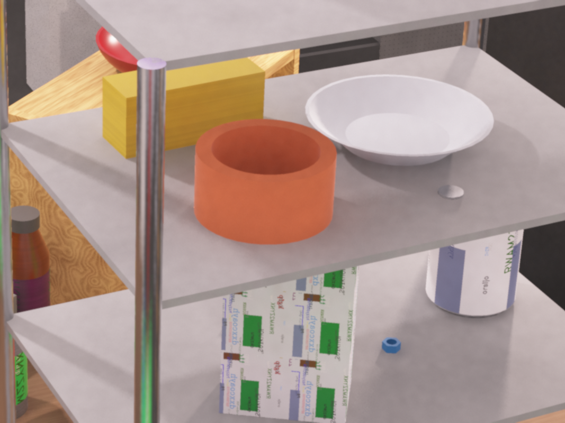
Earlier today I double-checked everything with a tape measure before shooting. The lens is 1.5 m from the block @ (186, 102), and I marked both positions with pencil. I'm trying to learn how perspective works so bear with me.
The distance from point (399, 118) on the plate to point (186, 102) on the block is 0.18 m.
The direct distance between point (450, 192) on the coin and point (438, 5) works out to 0.19 m.
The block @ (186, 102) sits 1.5 m from the camera.
